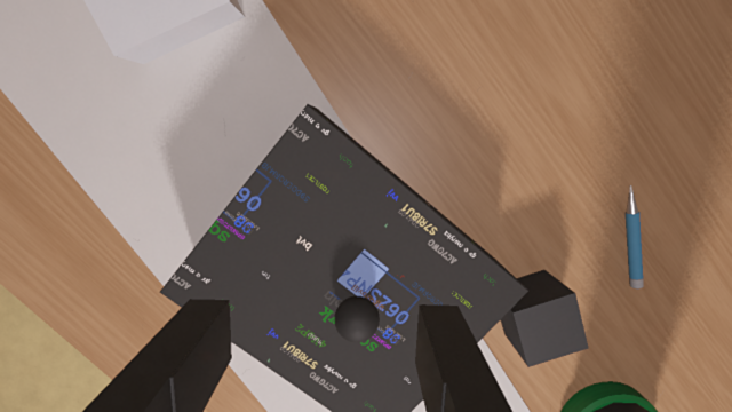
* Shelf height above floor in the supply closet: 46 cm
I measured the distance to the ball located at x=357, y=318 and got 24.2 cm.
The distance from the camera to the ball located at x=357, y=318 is 24.2 cm.
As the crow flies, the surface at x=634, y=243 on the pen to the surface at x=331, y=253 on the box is 25.8 cm.
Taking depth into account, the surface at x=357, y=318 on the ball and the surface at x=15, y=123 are 30.3 cm apart.
